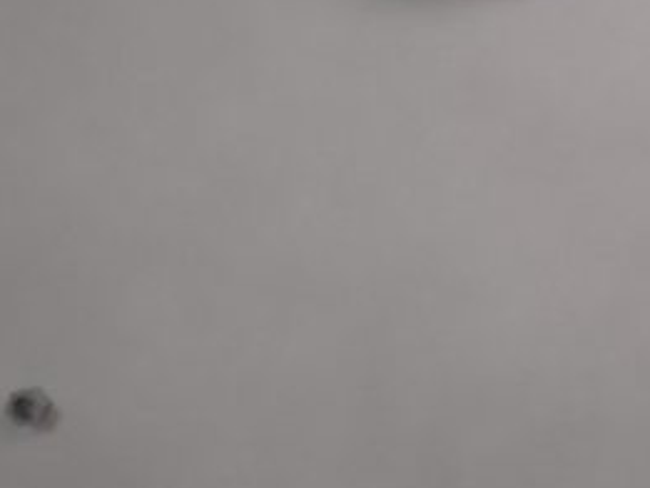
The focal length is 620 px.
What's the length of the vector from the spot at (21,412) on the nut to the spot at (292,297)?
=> 83 millimetres.
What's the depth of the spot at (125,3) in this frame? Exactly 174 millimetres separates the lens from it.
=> 174 millimetres.
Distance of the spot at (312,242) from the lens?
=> 169 millimetres.
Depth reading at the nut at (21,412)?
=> 177 millimetres.
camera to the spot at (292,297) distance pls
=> 170 millimetres.
